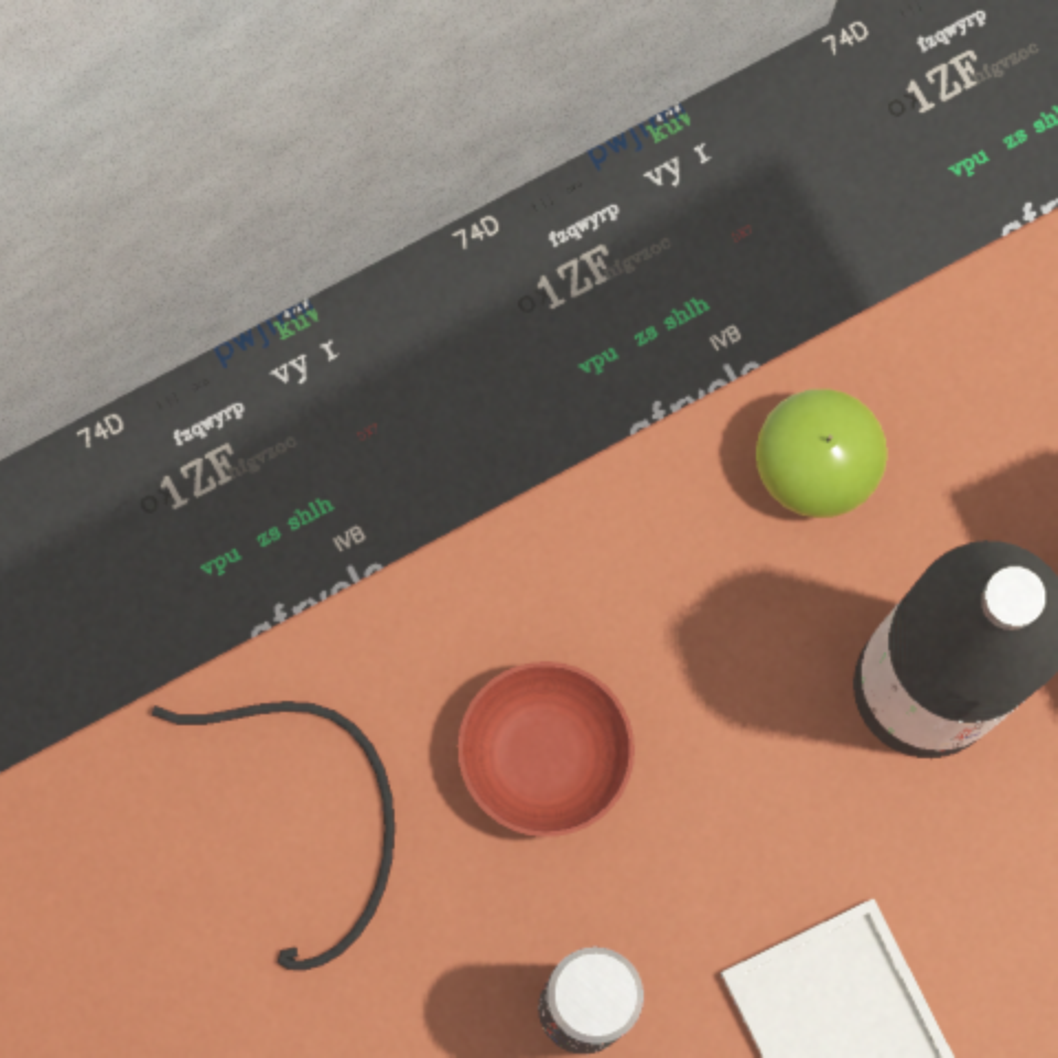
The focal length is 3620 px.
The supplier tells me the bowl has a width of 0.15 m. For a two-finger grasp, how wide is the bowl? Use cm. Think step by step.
Actual size = 15.0 cm (given)
No estimate is needed, so the answer is 15.0 cm.
